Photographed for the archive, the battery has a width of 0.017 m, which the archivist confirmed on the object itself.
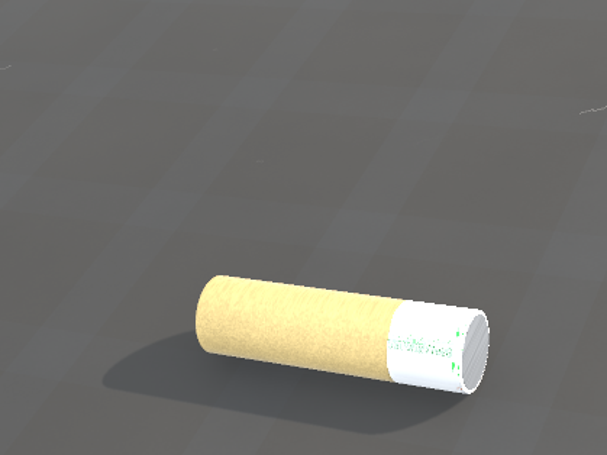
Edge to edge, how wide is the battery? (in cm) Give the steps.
Real size = 1.7 cm (from the question)
There's nothing to calculate: the width is 1.7 cm.
